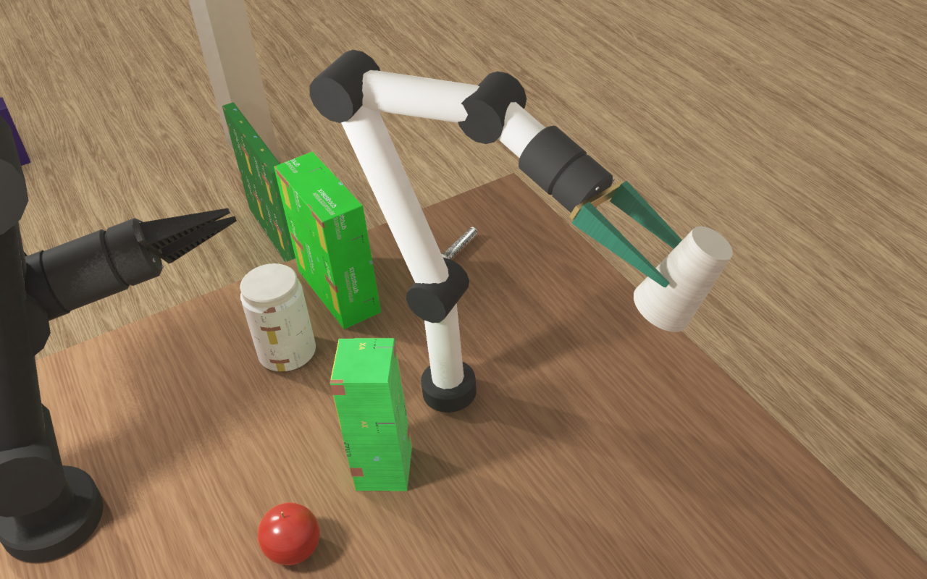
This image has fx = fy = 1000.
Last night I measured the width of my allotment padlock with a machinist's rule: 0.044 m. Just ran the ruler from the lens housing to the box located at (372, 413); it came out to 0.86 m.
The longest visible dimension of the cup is 0.08 m.
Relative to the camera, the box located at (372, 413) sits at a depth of 0.86 m.
